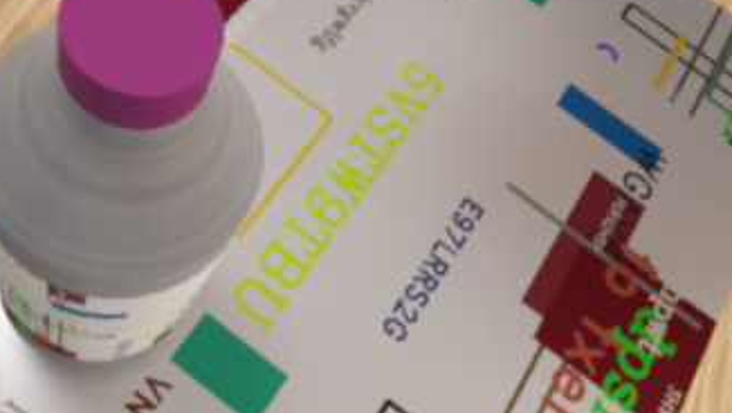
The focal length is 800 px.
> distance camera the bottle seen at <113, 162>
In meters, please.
0.151 meters
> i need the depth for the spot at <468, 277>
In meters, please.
0.327 meters
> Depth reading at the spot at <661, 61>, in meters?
0.408 meters
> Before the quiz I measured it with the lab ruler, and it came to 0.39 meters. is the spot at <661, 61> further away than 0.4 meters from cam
No
